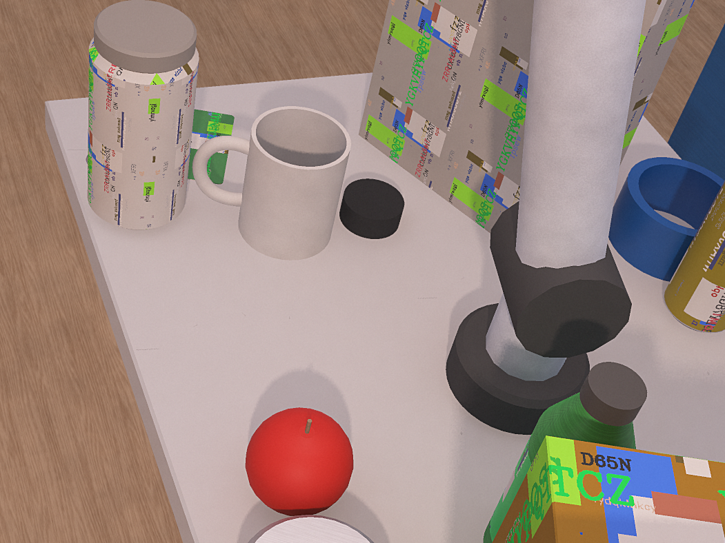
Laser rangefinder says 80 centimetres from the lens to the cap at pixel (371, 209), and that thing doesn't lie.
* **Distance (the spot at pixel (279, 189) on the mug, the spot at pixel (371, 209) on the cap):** 9 centimetres
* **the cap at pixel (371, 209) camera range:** 80 centimetres
